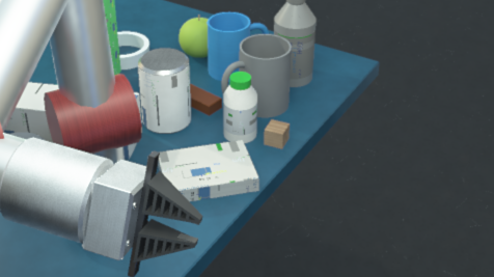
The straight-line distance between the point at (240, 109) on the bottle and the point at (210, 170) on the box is 10.7 cm.
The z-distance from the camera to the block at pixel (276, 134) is 106.9 cm.
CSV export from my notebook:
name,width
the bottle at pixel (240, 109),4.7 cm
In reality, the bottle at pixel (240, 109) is 4.7 cm wide.
